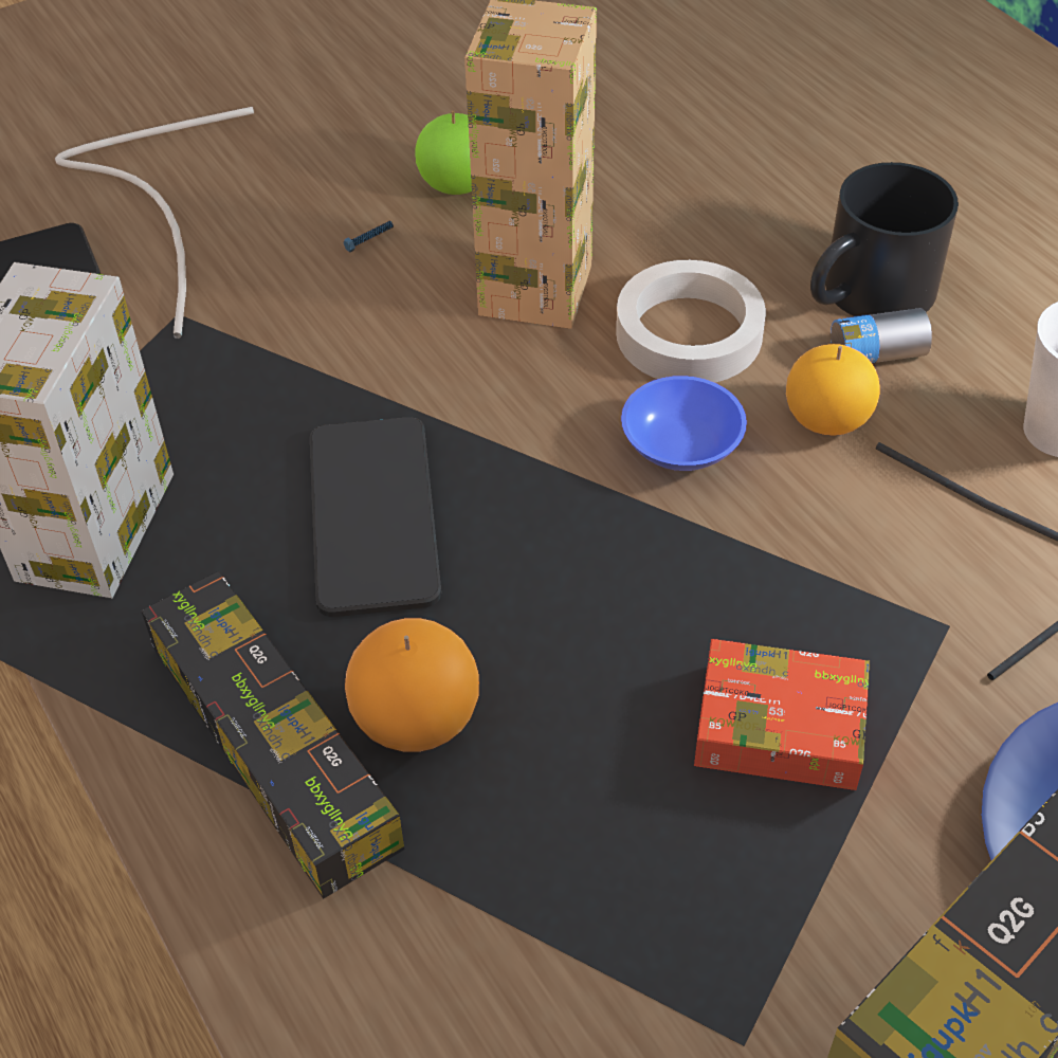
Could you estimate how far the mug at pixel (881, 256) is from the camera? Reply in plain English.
Depth: 1.078 m.
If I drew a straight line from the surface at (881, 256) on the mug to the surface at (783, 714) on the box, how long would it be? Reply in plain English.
I get 0.366 m.
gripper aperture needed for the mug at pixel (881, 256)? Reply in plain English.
0.079 m, roughly.
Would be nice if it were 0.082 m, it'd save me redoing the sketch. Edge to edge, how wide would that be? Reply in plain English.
About 0.079 m across.
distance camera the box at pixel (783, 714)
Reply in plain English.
About 0.875 m.
